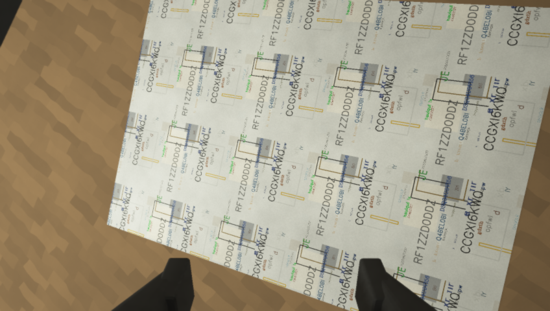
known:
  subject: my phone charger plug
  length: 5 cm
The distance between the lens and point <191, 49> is 26.6 cm.
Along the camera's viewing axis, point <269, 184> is 23.9 cm out.
